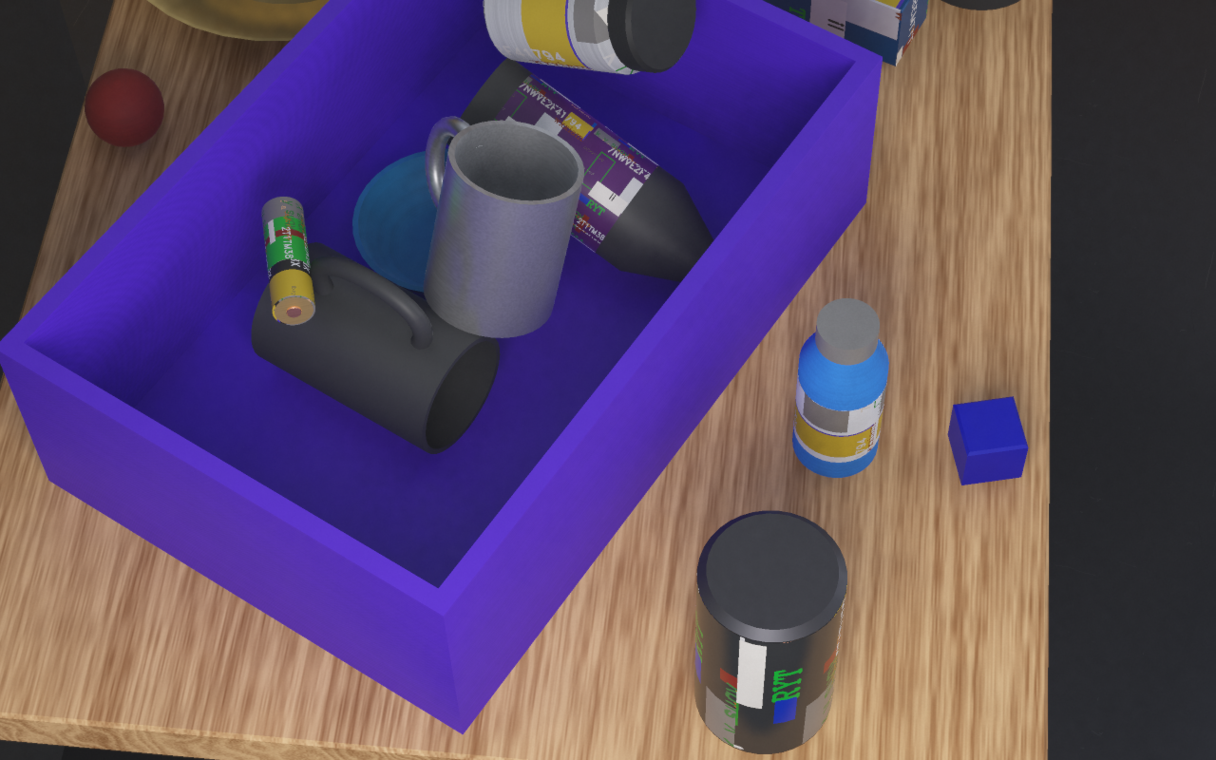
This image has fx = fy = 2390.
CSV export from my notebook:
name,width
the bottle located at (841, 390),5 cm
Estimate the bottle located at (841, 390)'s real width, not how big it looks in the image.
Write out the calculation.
Real size = 5.0 cm (from the question)
No estimate is needed, so the answer is 5.0 cm.
